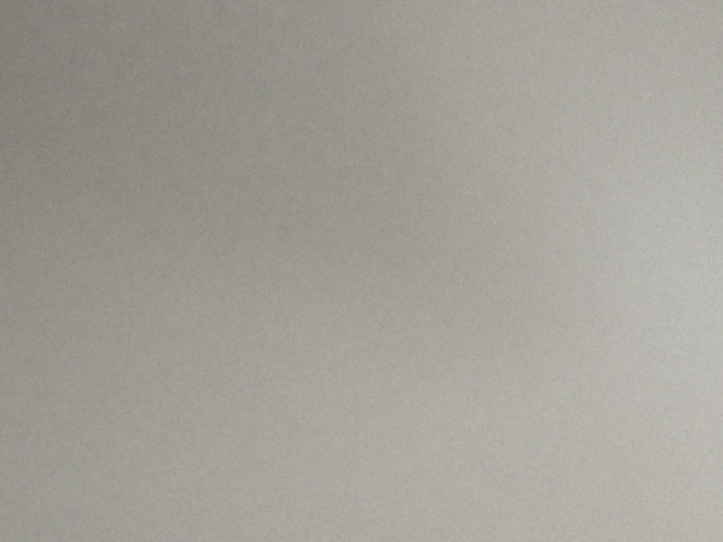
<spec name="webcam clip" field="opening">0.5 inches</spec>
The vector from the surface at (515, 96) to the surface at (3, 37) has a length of 3 inches.
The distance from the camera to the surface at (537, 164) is 4.2 inches.
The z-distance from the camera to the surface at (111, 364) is 4.9 inches.
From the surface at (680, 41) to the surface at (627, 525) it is 3.5 inches.
